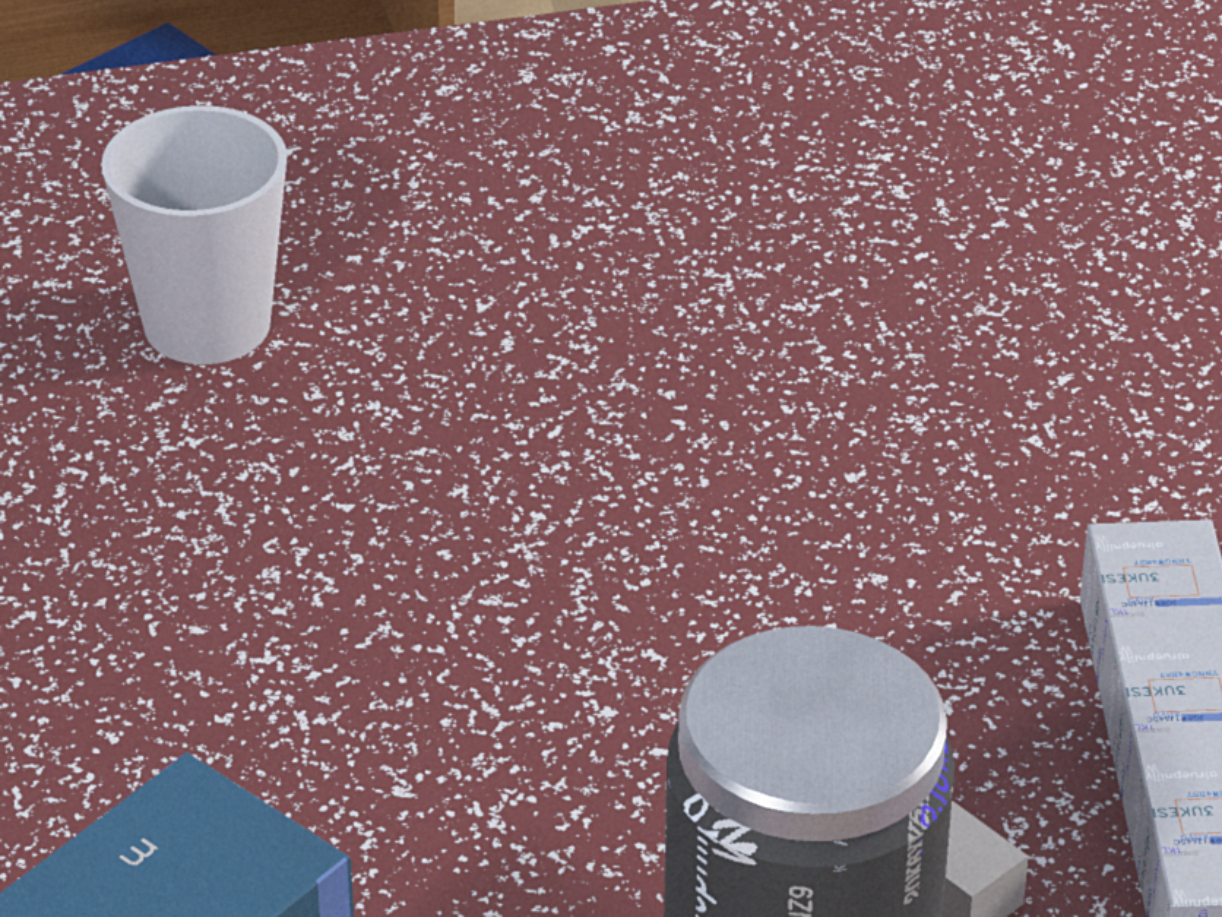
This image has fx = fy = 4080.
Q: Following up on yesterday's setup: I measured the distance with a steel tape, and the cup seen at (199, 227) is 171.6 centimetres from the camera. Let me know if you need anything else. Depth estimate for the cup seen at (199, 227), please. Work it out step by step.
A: Distance: about 171.6 cm (your figure)
There's nothing to calculate: the depth is 171.6 cm.
